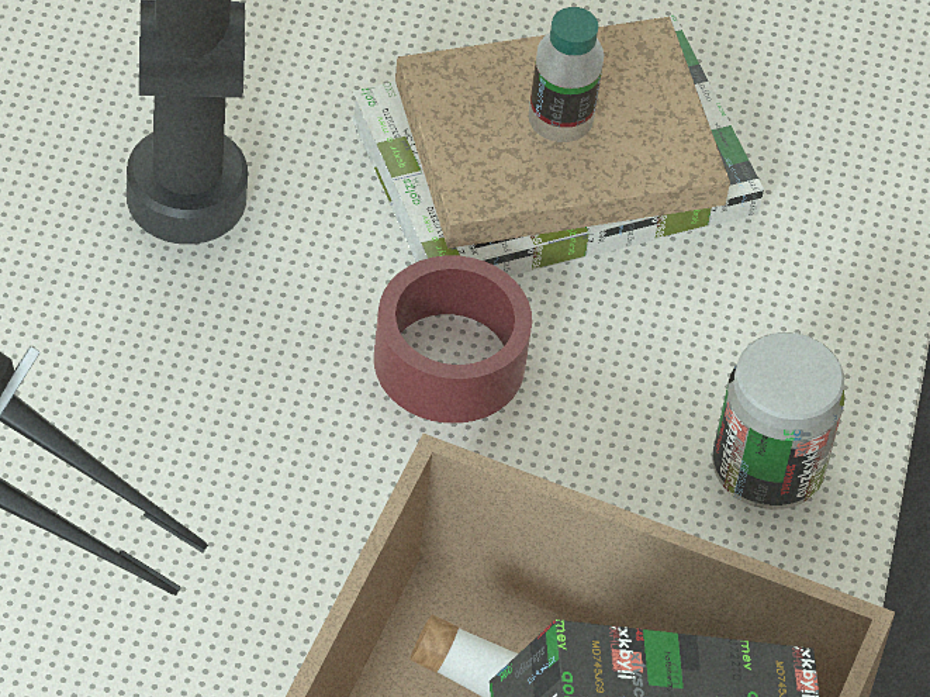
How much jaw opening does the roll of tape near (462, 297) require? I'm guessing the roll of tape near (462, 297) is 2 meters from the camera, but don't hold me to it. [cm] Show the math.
Depth ≈ 256.5 cm
Edge pixels: (375, 328), (526, 349)
Apparent size = √((526 - 375)² + (349 - 328)²) = 152 px
Focal length ≈ 4060 px
Real size = depth × apparent size / focal length = 256.5 × 152 / 4060 = 9.6 cm
